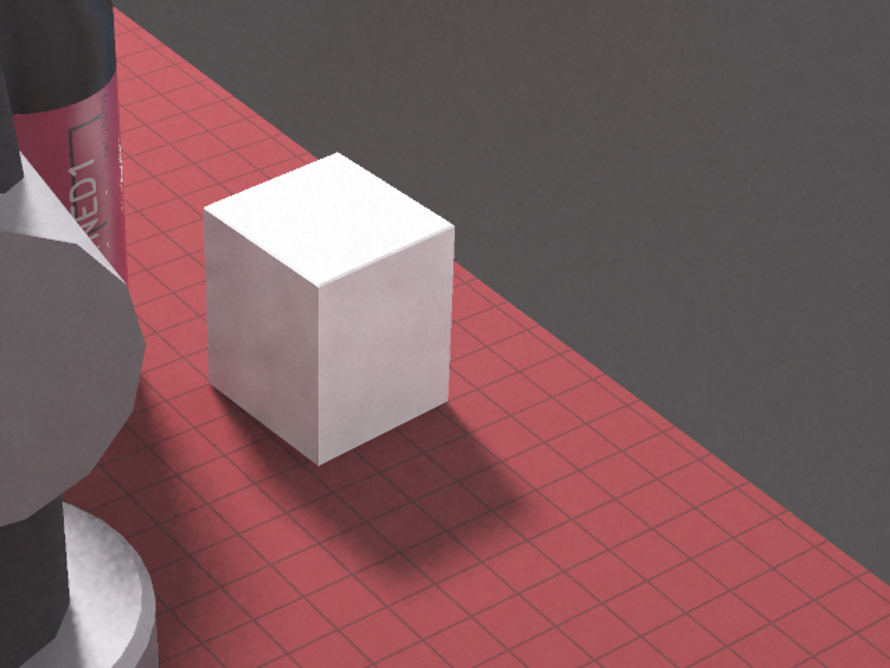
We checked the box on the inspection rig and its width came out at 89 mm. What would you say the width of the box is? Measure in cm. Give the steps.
Real size ≈ 8.9 cm, as given
There's nothing to calculate: the width is 8.9 cm.
